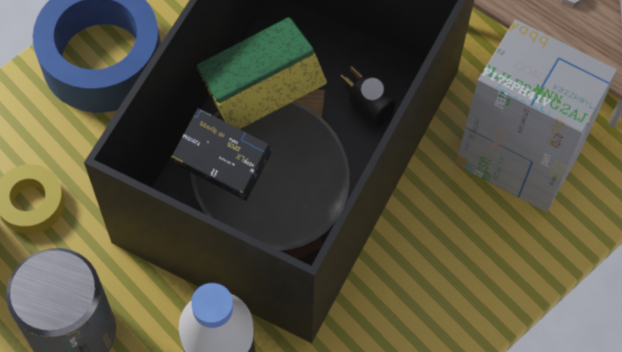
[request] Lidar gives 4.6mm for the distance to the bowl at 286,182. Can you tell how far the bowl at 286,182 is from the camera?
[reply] I think there's been a mix-up: it looks like 1163mm, not 4.6mm.
